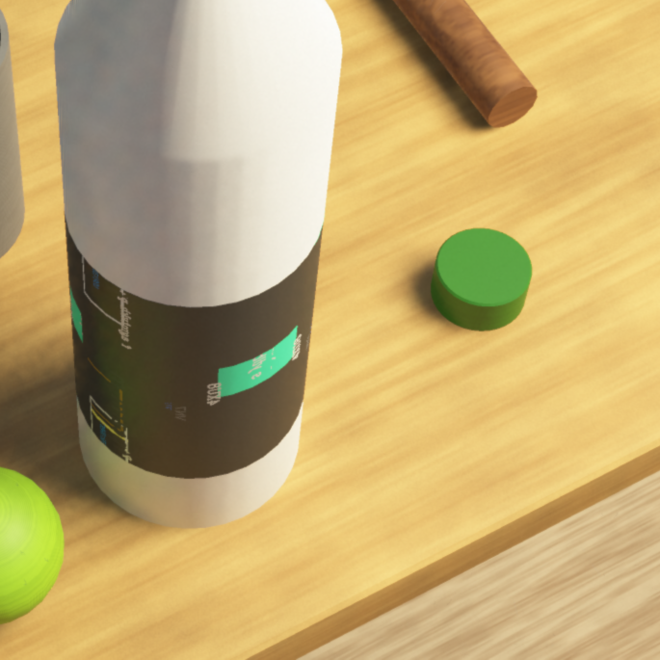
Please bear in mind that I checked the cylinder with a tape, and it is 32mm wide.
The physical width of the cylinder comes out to 32mm.
